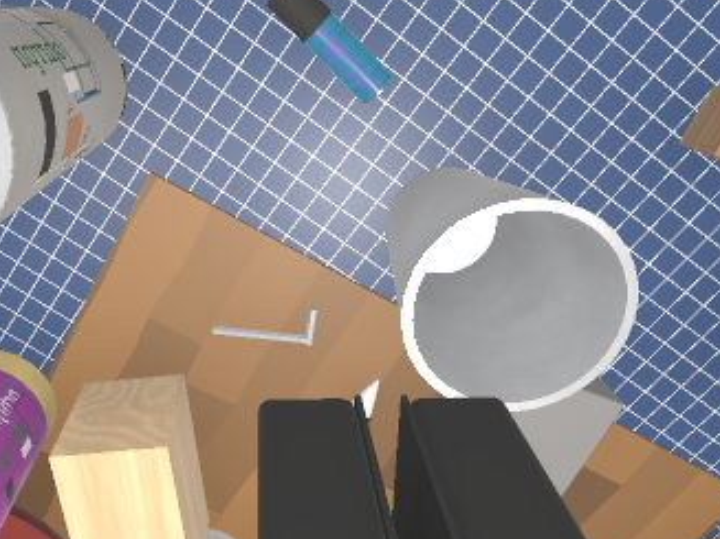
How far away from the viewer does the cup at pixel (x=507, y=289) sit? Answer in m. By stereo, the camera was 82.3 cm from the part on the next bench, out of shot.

0.264 m

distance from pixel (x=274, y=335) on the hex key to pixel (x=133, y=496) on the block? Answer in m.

0.085 m

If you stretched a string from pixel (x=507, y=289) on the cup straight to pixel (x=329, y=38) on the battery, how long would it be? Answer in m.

0.11 m

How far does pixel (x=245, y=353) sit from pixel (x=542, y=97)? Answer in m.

0.154 m

